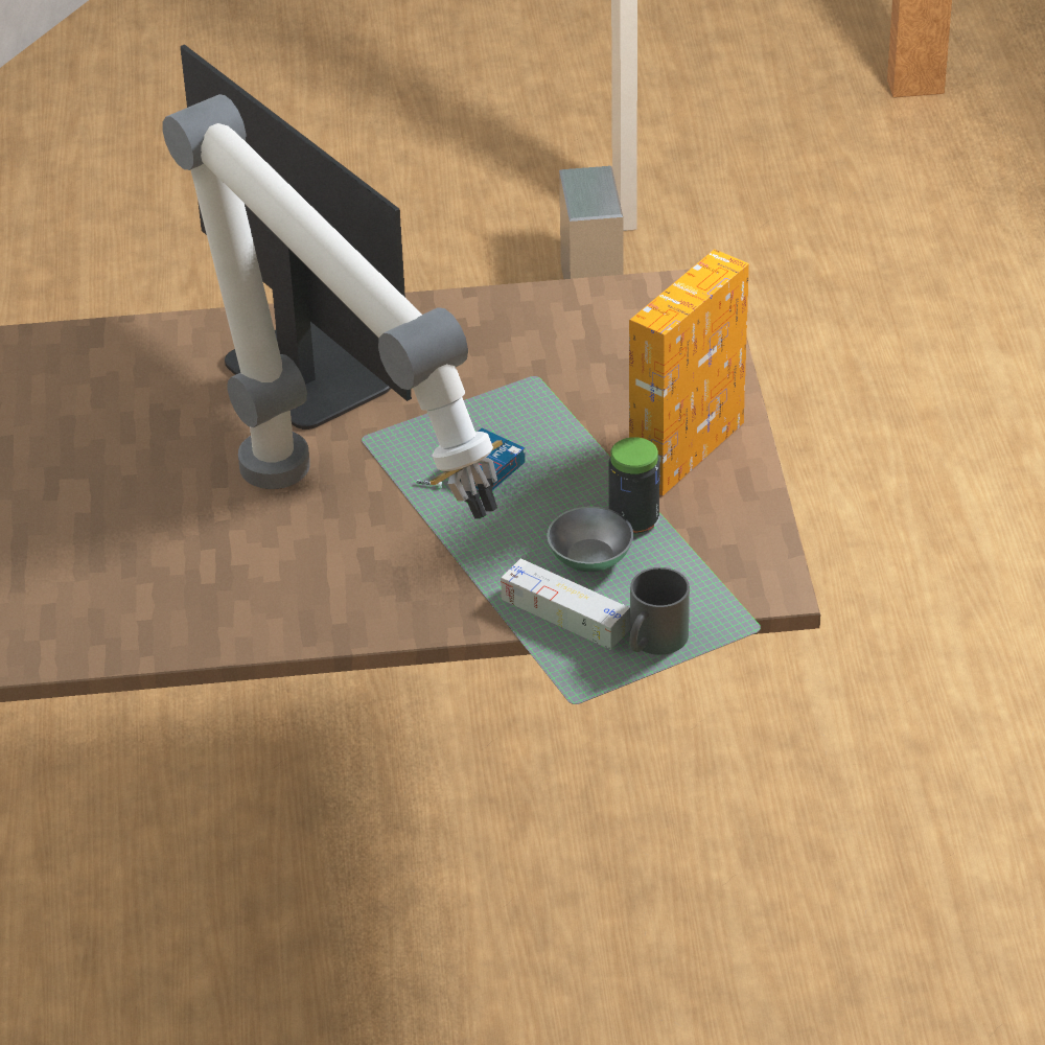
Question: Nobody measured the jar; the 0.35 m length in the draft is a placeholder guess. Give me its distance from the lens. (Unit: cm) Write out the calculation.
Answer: Physical span ≈ 13.4 cm
Edge pixels: (633, 437), (633, 533)
Apparent span = 533 − 437 = 96 px
Focal length ≈ 2990 px
Depth = focal length × physical span / apparent span = 2990 × 13.4 / 96 = 417.4 cm
